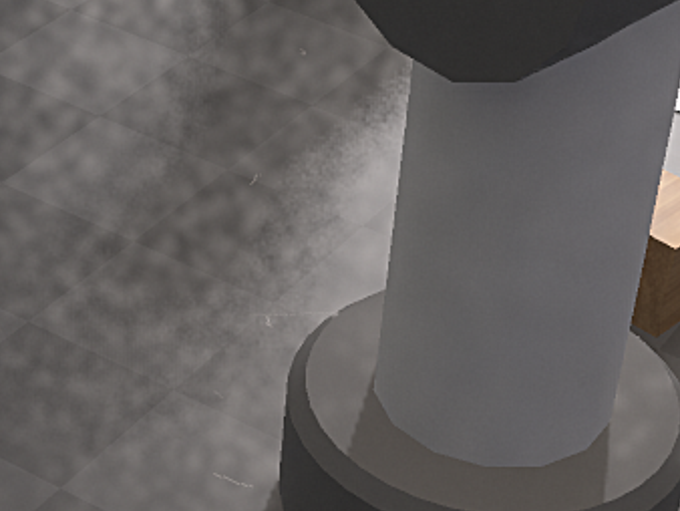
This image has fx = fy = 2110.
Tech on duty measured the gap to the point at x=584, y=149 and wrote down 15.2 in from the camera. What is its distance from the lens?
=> 15.2 in
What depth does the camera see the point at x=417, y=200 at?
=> 16 in
